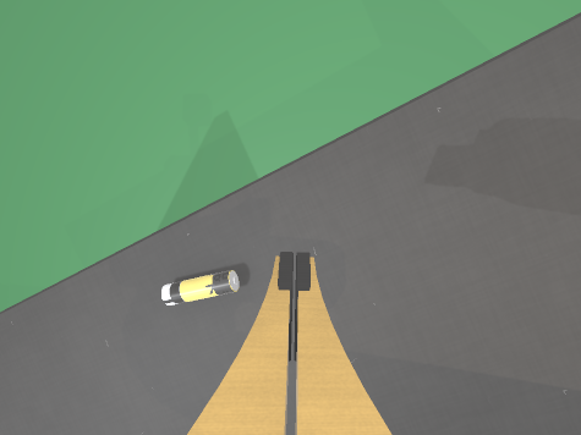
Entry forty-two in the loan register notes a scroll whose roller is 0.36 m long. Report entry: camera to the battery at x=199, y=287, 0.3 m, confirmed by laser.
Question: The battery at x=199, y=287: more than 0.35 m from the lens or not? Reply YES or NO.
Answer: NO

